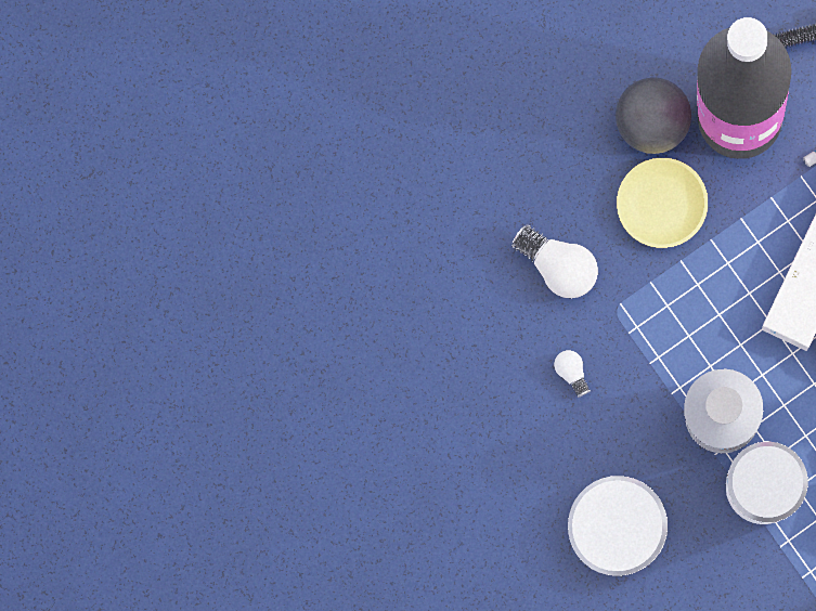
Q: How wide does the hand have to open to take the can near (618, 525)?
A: Close to 0.08 metres.
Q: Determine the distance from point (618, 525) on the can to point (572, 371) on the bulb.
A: roughly 0.14 metres
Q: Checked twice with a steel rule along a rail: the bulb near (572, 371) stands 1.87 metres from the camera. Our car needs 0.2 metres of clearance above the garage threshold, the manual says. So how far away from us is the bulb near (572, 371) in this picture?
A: According to the information above, 1.87 metres.
